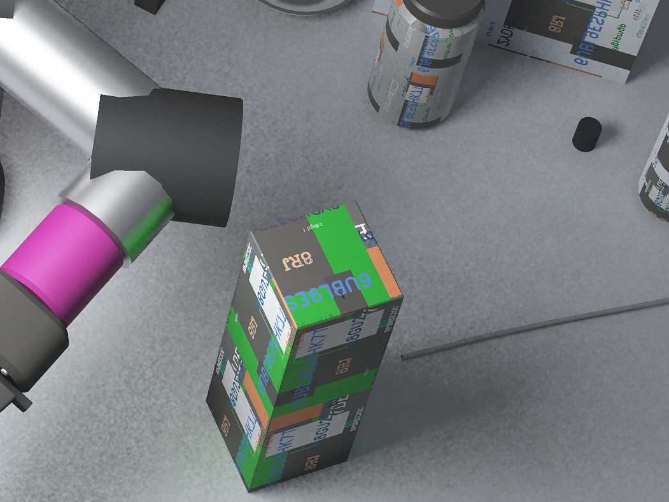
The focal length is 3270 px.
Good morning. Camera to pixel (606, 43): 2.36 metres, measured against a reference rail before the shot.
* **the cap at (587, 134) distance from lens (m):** 2.34
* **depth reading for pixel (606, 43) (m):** 2.36
